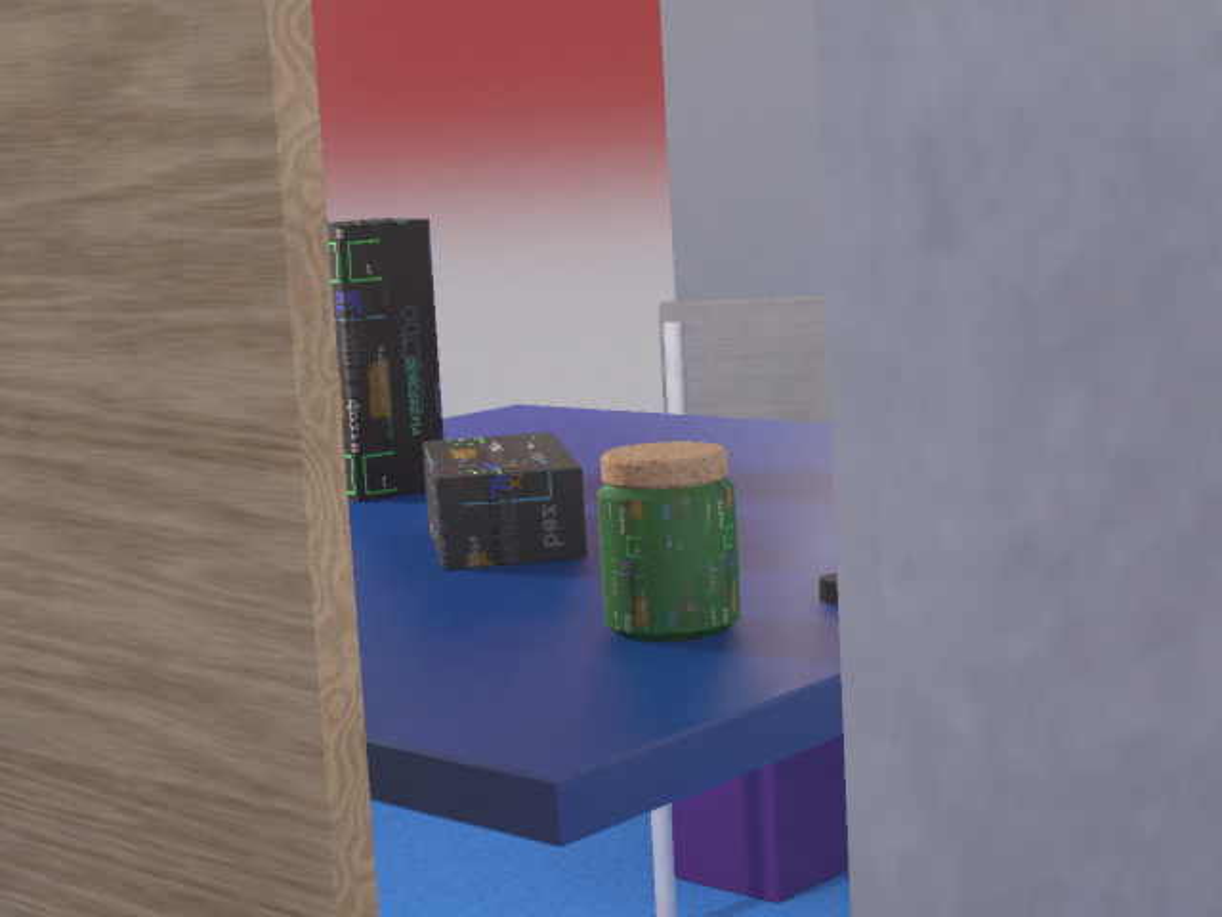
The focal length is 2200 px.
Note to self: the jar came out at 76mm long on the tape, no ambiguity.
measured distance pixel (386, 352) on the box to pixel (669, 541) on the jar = 399mm
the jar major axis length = 76mm
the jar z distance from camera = 812mm
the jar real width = 51mm
